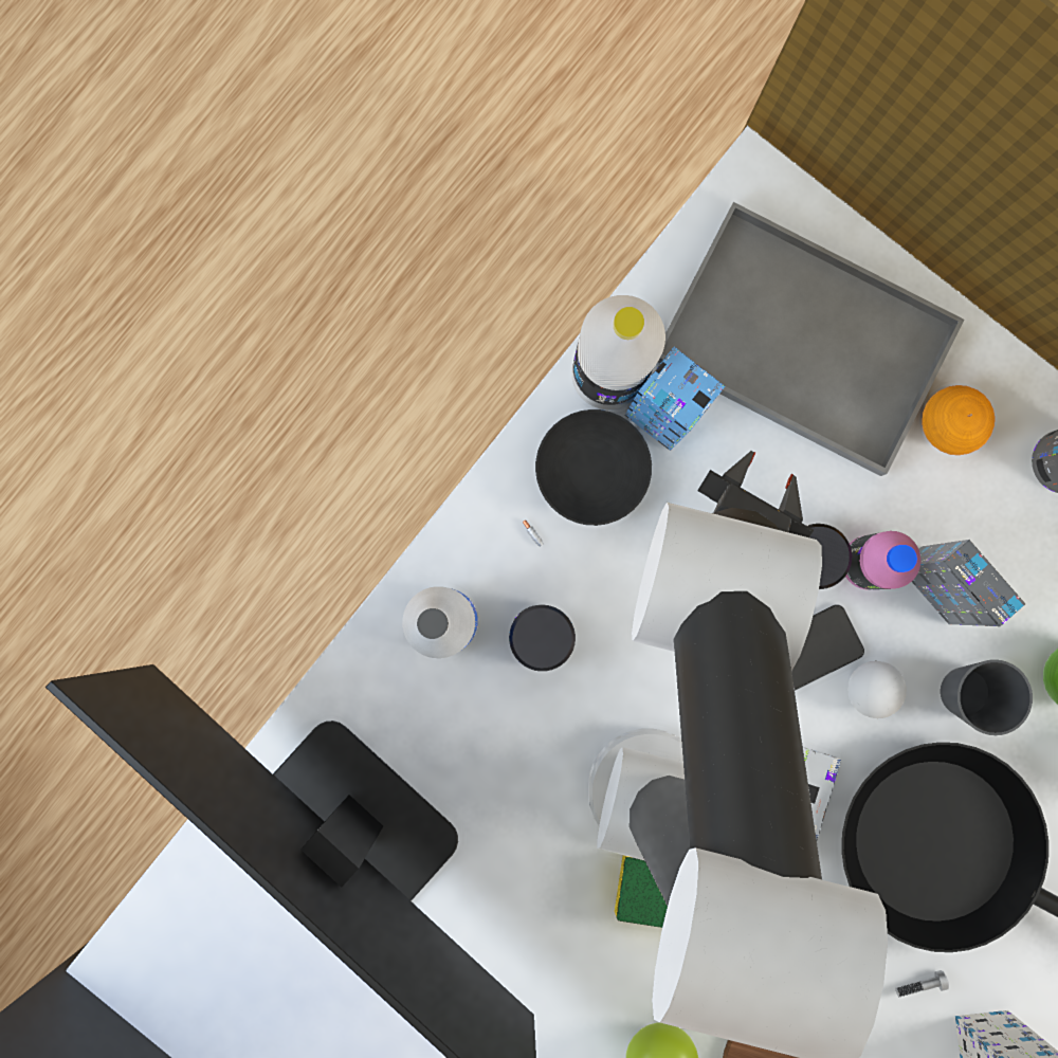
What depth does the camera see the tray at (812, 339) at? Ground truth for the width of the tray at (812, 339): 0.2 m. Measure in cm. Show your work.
Actual size = 20.0 cm, as given
Edges: (768, 418), (849, 260)
Size in pixels = √((849 - 768)² + (418 - 260)²) = 178 px
Focal length ≈ 1430 px
Distance from the camera = focal length · actual size / size in pixels = 1430 · 20.0 / 178 = 160.7 cm
